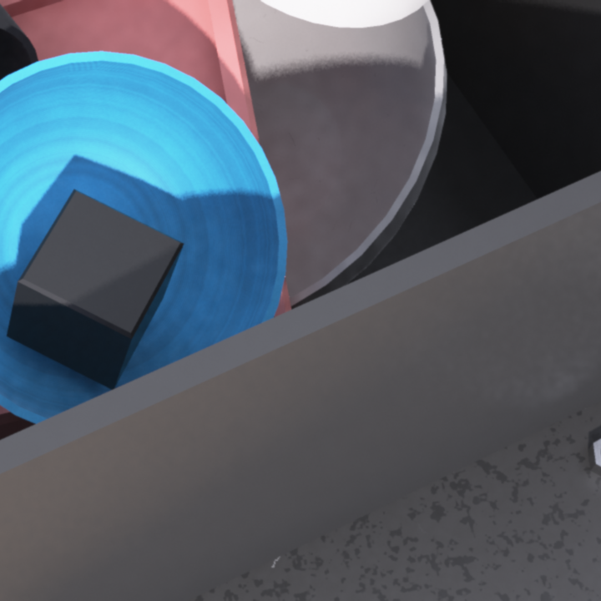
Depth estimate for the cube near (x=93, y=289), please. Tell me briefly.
Approximately 49.2 centimeters.
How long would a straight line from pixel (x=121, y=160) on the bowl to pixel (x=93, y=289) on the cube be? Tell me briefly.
Close to 7.4 centimeters.
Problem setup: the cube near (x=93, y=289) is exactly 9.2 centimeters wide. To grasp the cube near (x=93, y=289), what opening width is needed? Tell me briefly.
The stated value is 9.2 centimeters.
